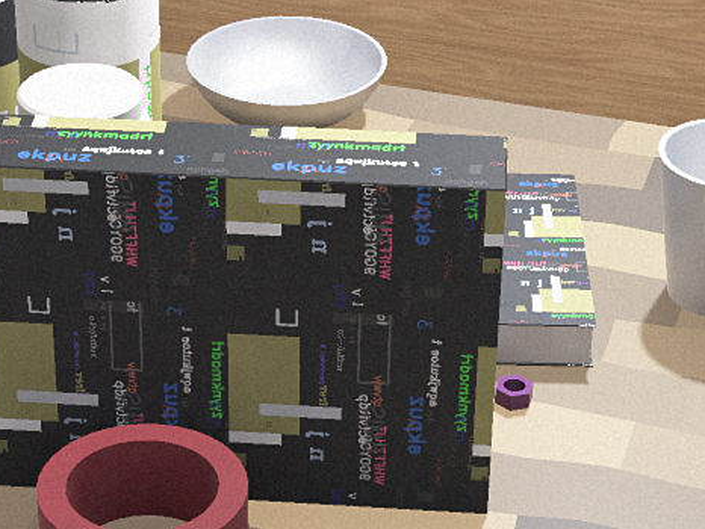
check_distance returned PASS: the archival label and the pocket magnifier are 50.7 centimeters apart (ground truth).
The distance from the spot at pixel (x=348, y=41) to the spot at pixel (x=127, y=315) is 49.8 centimeters.
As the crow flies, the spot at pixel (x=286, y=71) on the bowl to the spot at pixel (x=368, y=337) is 49.7 centimeters.
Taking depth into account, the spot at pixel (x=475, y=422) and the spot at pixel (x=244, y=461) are 12.3 centimeters apart.
